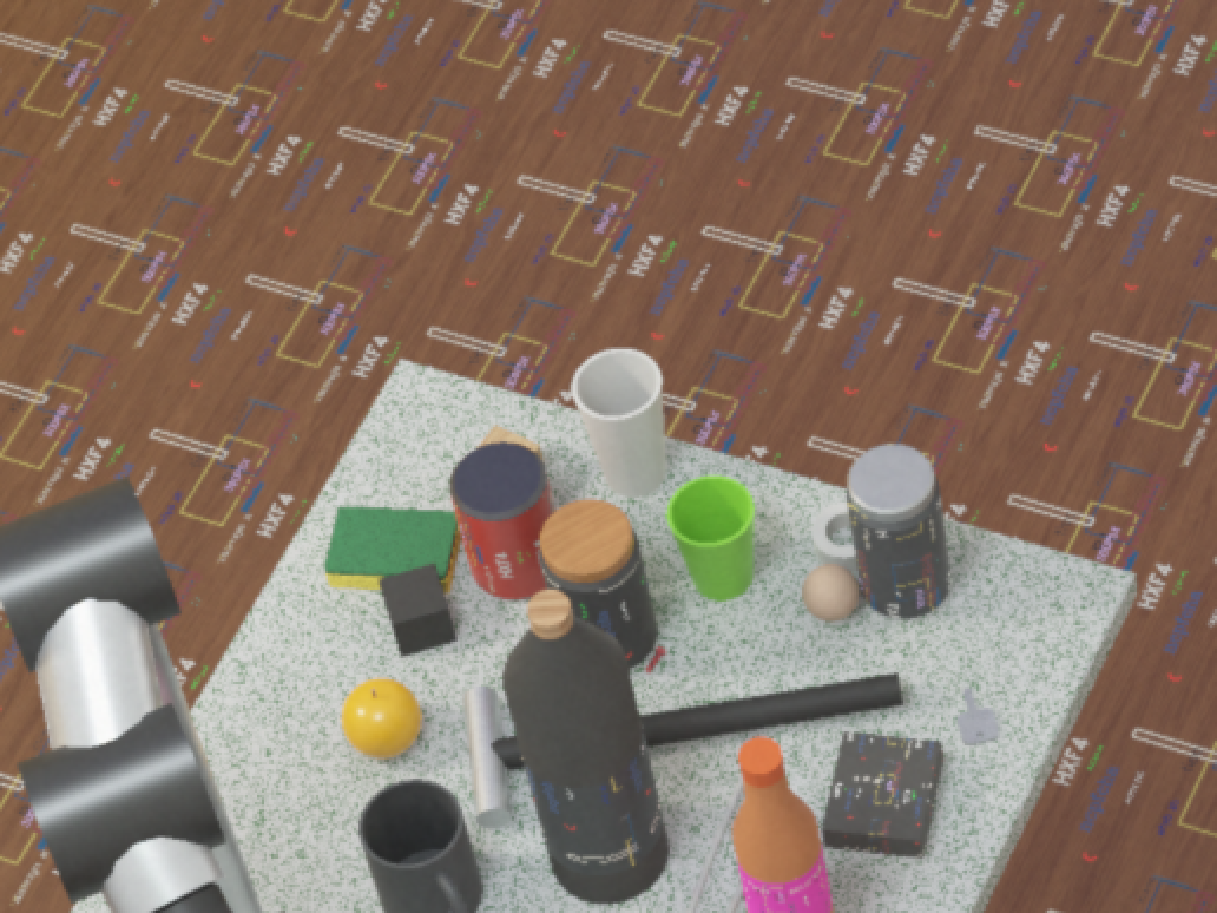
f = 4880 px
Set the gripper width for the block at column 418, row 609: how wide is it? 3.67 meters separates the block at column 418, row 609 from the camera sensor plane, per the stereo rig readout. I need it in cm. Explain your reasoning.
Distance = 367.0 cm (as stated)
Edge pixels: (391, 617), (448, 601)
Apparent size = sqrt((448 - 391)**2 + (617 - 601)**2) = 59 px
Actual size = distance * apparent size / focal length = 367.0 * 59 / 4880 = 4.4 cm
